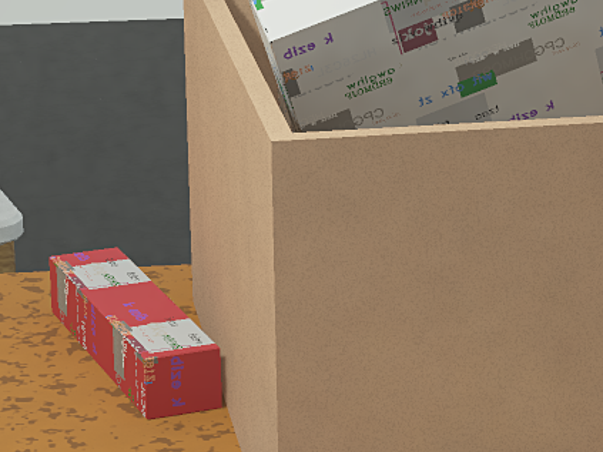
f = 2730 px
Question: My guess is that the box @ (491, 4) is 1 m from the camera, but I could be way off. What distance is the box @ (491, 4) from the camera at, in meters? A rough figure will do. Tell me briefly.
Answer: Roughly 1.4 m from the viewpoint.

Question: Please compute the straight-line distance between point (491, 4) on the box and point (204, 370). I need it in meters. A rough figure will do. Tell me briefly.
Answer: They're about 0.3 m apart.

